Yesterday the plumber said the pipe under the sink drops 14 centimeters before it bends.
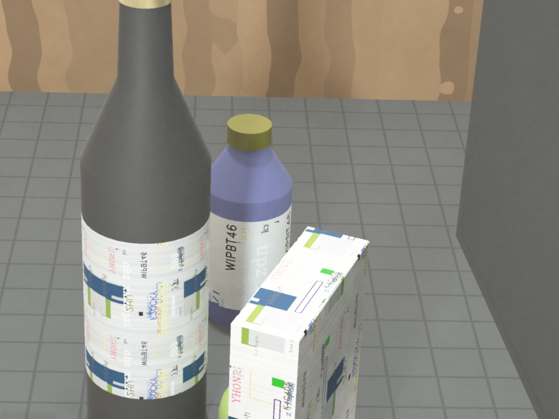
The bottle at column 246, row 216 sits 99 centimeters from the camera.
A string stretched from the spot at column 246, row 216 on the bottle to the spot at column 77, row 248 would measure 18 centimeters.
